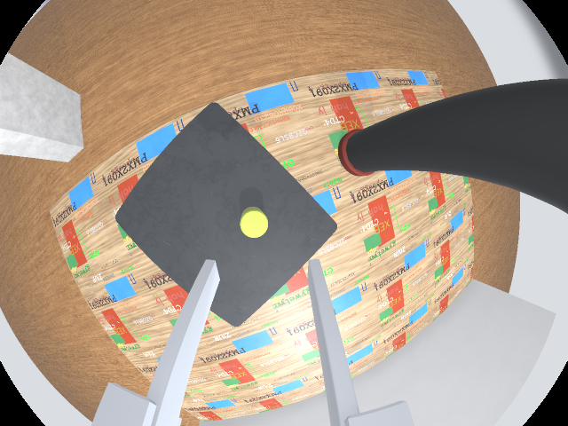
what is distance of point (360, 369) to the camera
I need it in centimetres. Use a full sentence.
The camera sees point (360, 369) at a depth of 43.7 cm.
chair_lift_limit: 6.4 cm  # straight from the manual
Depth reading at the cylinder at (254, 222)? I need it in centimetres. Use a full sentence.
The z-distance from the camera to the cylinder at (254, 222) is 26.9 cm.
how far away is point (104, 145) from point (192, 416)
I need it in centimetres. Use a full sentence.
Between point (192, 416) and point (104, 145), the distance is 237.1 cm.
